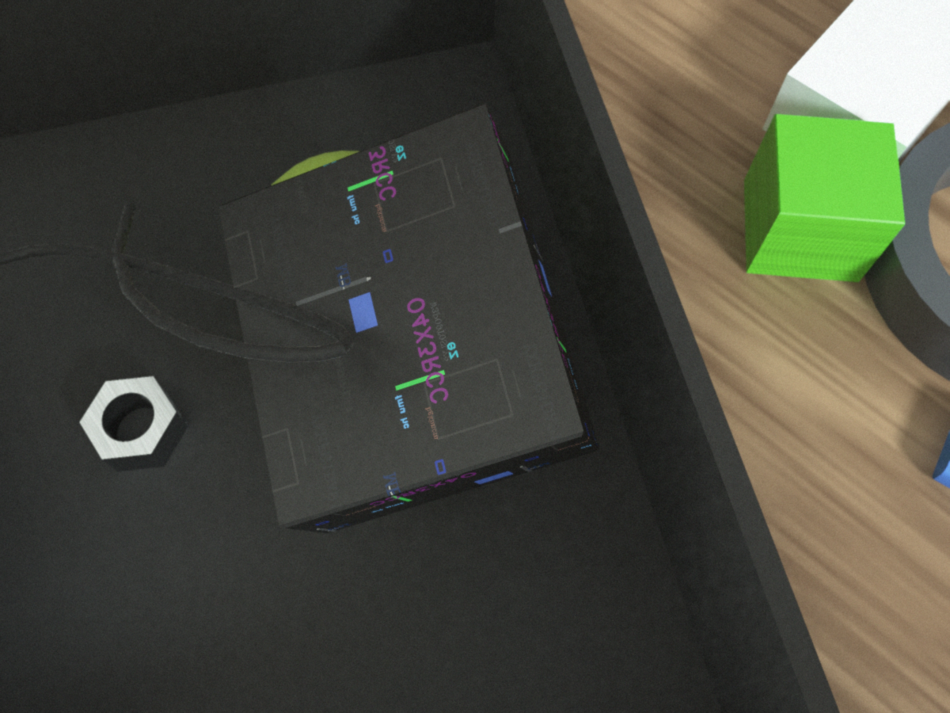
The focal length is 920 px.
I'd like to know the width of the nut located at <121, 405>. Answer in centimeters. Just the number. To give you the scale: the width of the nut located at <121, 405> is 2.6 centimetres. 2.6
